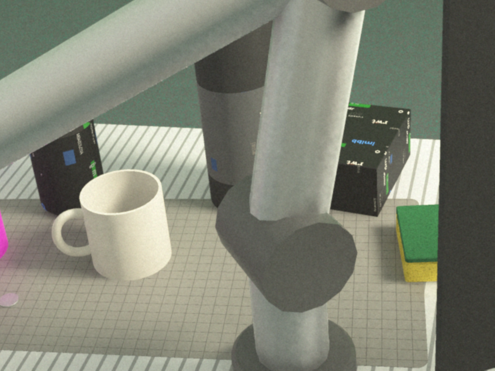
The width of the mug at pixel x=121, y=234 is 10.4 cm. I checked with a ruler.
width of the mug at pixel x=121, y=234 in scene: 10.4 cm
